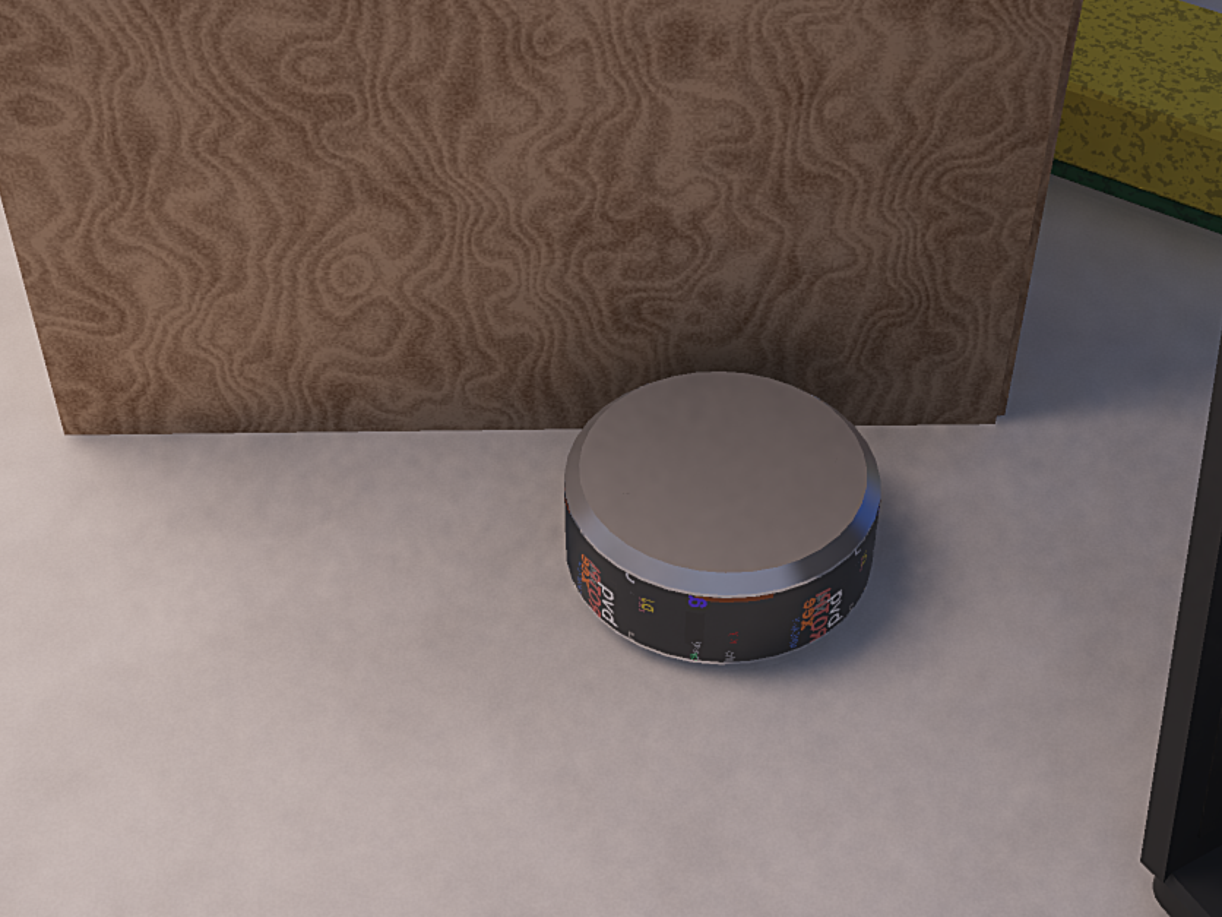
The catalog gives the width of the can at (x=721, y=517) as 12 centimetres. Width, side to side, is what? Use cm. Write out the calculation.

Physical size = 12.0 cm (given)
So the width is 12.0 cm.
